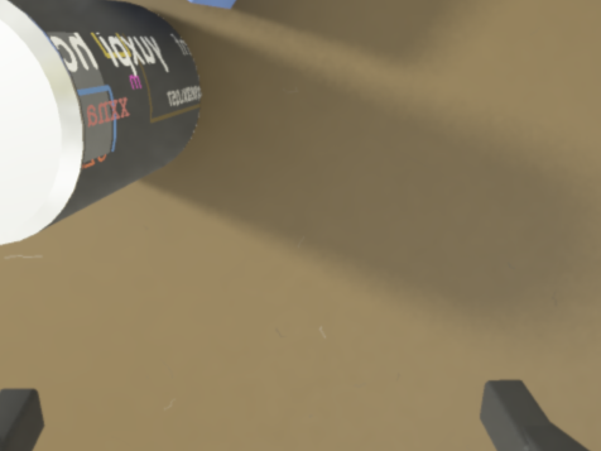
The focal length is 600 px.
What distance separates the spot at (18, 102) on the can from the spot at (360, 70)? 13.8 centimeters.
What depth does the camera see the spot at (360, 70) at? 24.9 centimeters.
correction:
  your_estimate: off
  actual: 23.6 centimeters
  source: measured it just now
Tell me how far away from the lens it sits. 23.6 centimeters.
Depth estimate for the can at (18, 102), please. 15.1 centimeters.
